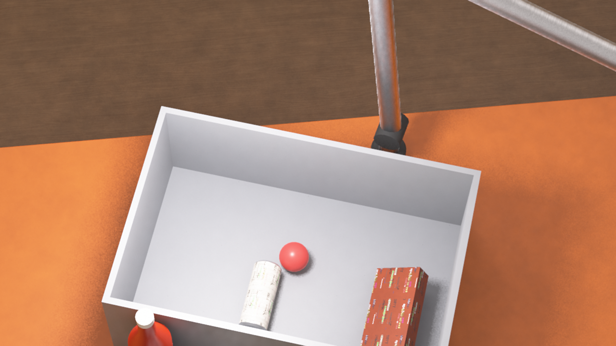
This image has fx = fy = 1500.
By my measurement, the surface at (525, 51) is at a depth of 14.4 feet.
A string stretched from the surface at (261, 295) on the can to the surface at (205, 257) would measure 0.6 feet.
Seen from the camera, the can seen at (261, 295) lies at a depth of 10.5 feet.
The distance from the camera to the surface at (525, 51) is 14.4 feet.
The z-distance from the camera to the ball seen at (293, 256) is 10.6 feet.
